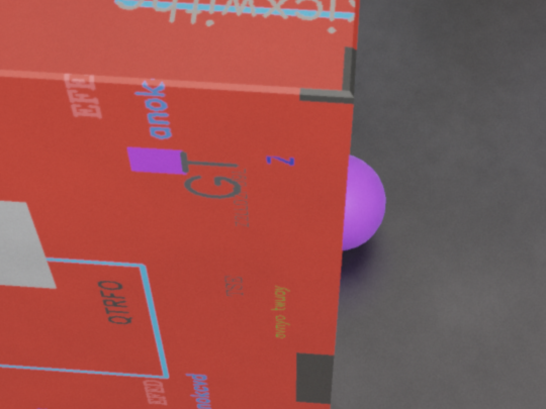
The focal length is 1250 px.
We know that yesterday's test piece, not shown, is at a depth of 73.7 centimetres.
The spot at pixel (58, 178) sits 23.9 centimetres from the camera.
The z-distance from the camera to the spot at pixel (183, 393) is 32.9 centimetres.
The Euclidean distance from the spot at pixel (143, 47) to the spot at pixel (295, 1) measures 2.8 centimetres.
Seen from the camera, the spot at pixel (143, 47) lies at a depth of 21.3 centimetres.
